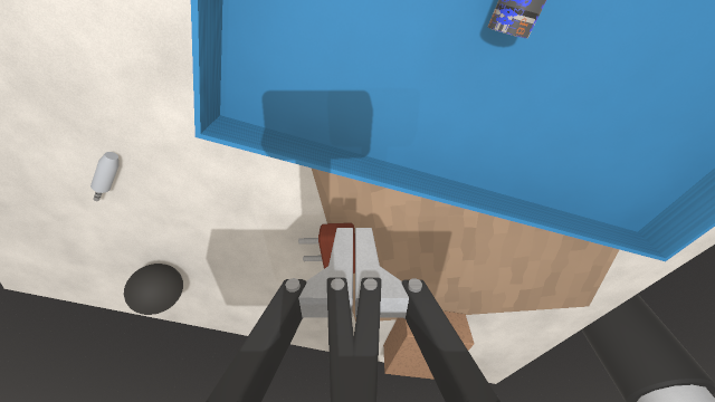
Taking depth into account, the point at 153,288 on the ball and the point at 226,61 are 17.8 cm apart.
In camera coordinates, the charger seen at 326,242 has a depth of 20.6 cm.
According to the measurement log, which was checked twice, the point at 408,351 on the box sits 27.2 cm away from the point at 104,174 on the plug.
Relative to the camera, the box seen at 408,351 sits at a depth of 27.3 cm.
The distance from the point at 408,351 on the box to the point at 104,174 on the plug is 27.2 cm.
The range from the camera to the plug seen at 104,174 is 18.7 cm.
